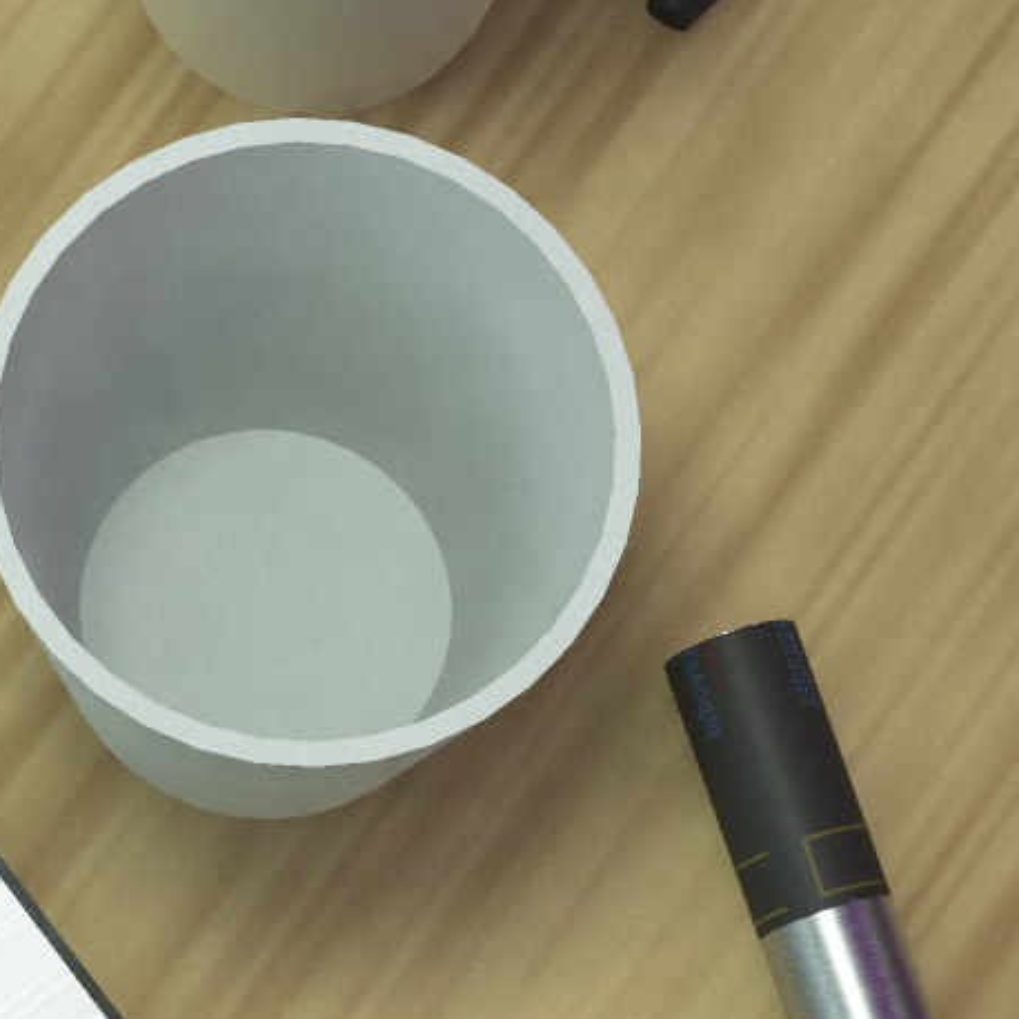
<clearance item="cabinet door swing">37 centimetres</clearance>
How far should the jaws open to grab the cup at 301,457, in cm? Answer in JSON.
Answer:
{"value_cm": 8}
